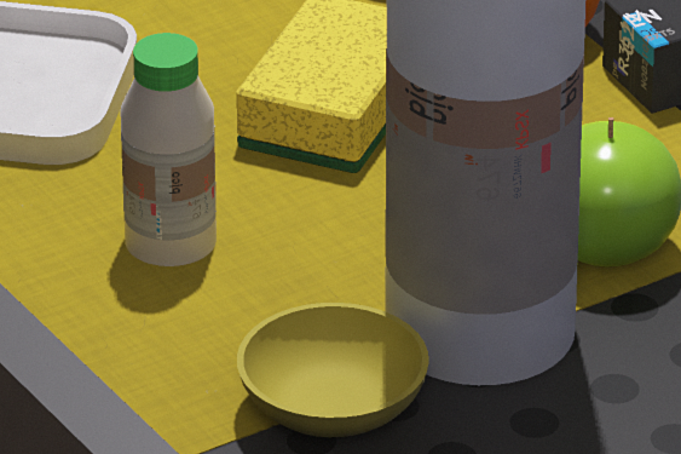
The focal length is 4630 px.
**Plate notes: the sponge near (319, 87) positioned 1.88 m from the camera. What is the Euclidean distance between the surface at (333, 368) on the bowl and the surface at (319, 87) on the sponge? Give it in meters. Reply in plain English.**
Straight line: 0.16 m.

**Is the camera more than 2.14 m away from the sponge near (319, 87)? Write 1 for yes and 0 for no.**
0

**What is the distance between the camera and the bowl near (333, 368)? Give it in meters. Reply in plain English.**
1.77 m.

